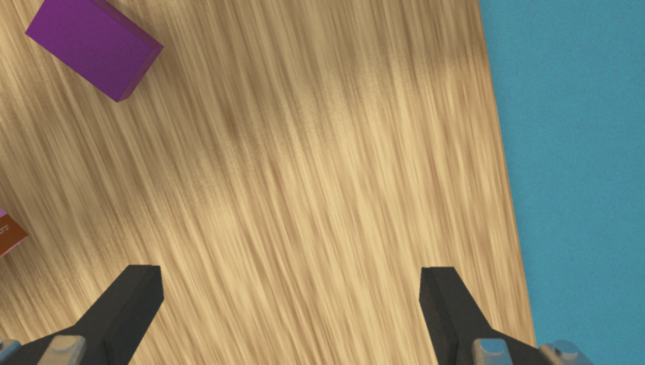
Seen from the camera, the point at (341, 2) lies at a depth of 30 centimetres.
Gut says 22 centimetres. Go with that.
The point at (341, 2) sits 30 centimetres from the camera.
